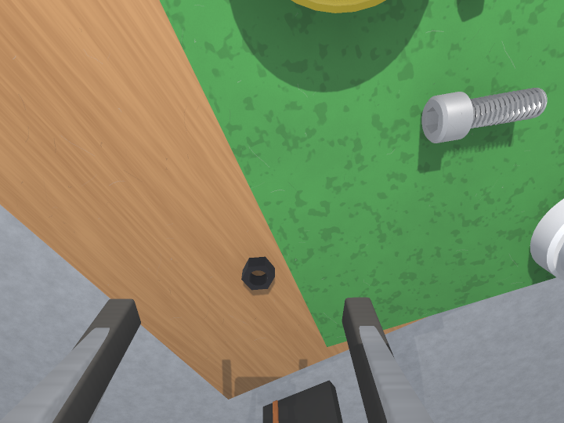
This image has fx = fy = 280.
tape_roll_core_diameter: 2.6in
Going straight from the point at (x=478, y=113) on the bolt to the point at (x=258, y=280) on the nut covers 8.2in.
